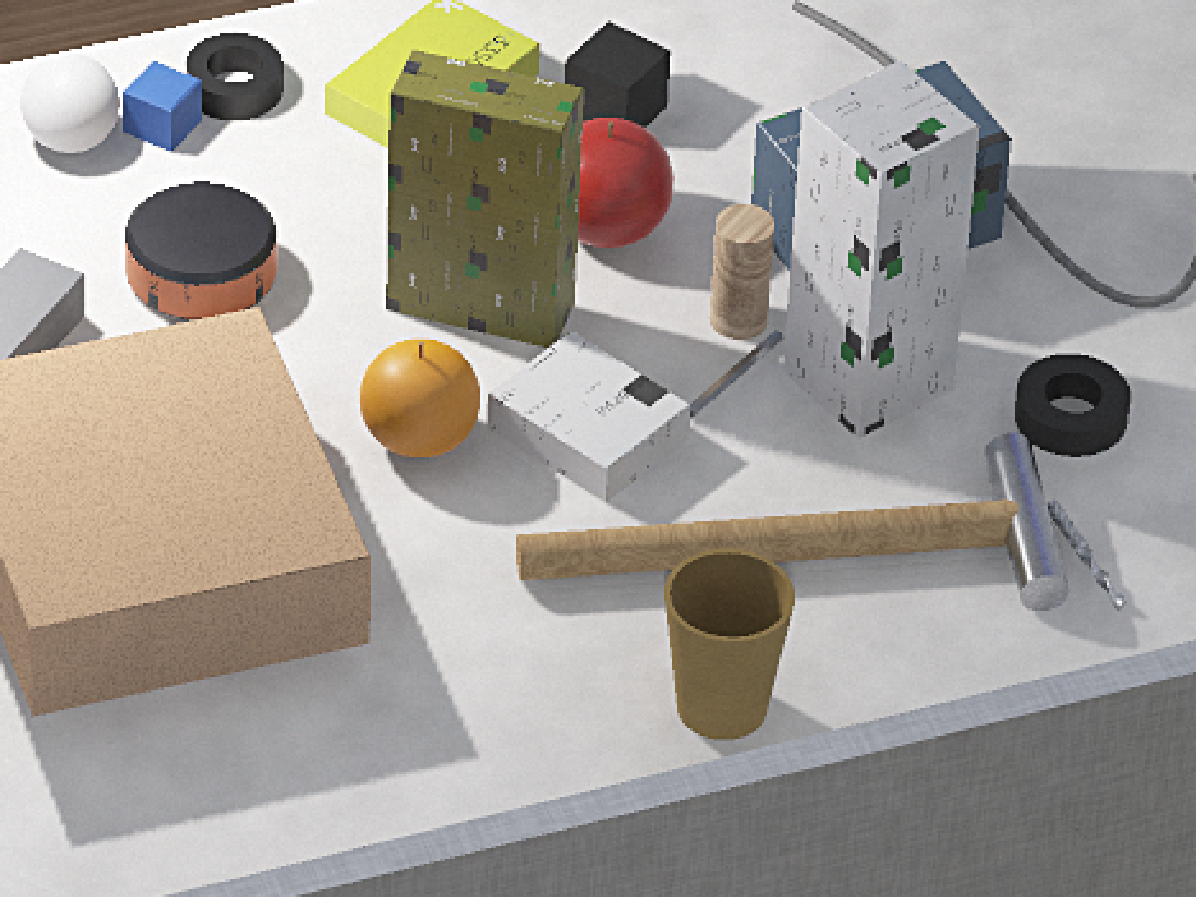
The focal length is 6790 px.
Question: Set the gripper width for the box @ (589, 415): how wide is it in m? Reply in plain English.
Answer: Measured across, the box @ (589, 415) comes to 0.09 m.

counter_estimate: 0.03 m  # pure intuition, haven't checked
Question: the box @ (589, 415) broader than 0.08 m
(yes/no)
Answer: yes

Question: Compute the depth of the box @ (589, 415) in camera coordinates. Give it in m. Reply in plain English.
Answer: Seen from the camera, the box @ (589, 415) lies at a depth of 3.7 m.

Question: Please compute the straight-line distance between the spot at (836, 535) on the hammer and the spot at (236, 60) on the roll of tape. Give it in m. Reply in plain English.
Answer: Going straight from the spot at (836, 535) on the hammer to the spot at (236, 60) on the roll of tape covers 0.52 m.

